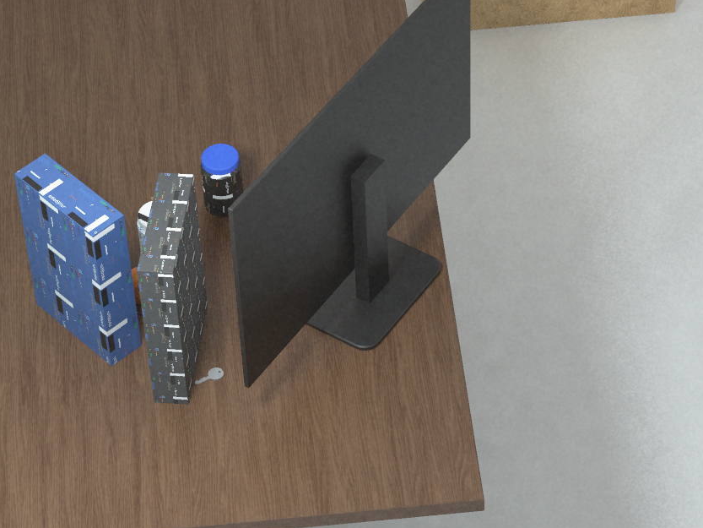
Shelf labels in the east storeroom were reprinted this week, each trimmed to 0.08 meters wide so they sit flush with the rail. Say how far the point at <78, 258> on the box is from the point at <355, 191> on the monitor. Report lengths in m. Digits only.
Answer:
0.42
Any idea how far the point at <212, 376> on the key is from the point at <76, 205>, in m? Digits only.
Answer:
0.35
